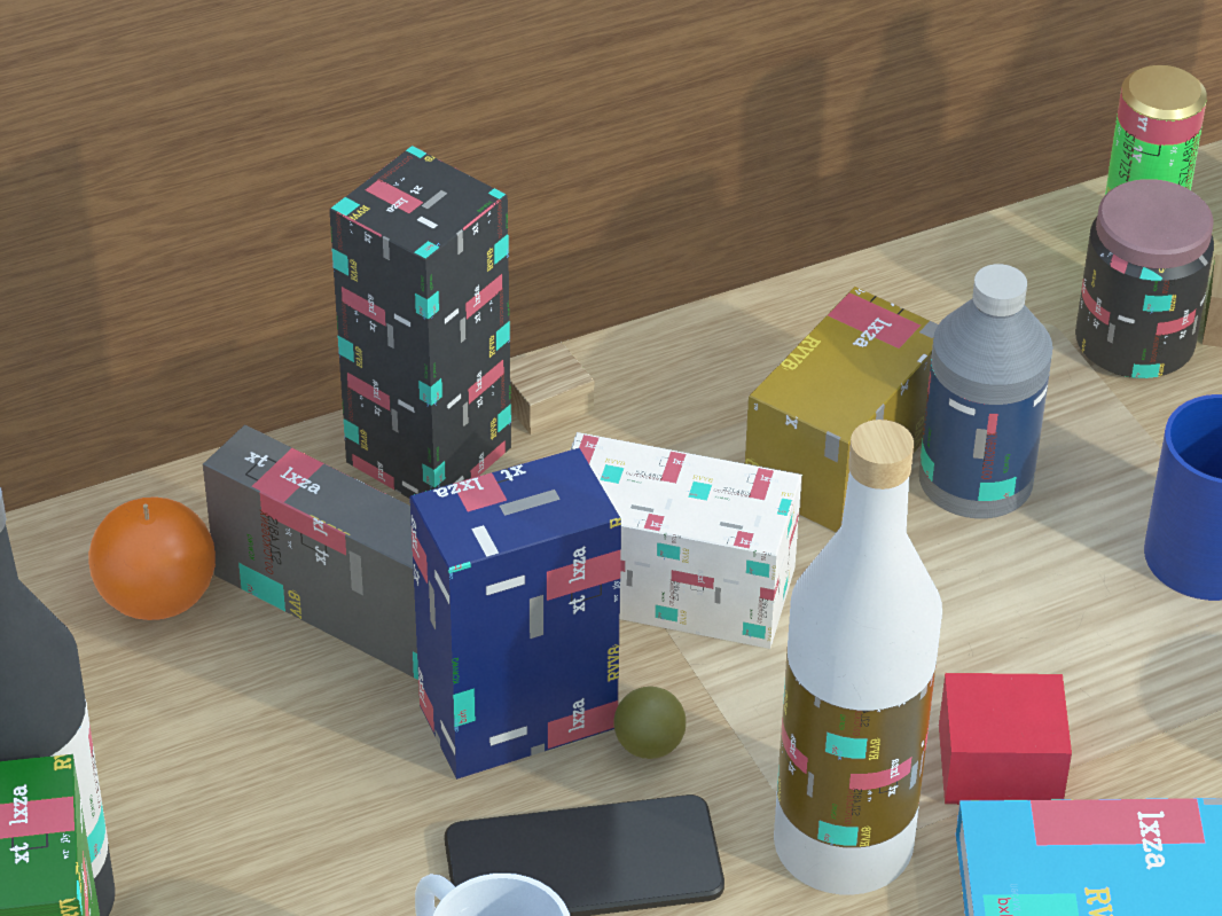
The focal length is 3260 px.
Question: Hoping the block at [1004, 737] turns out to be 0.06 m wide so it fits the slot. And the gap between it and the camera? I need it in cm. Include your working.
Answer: Real size: about 6.9 cm
Edge pixels: (940, 739), (1069, 733)
Size in pixels = sqrt((1069 - 940)^2 + (739 - 733)^2) = 129 px
Distance = focal length * real size / size in pixels = 3260 * 6.9 / 129 = 174.4 cm
